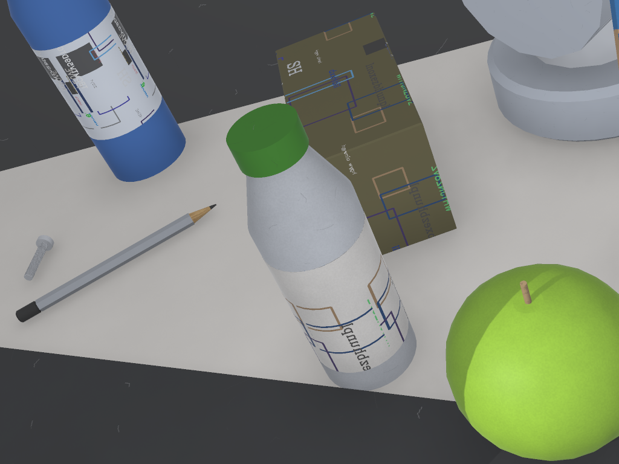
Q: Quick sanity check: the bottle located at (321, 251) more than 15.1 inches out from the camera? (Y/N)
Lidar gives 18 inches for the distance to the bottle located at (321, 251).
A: Y
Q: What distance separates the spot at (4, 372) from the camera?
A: 26.5 inches
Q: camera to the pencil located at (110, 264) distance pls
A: 28.4 inches
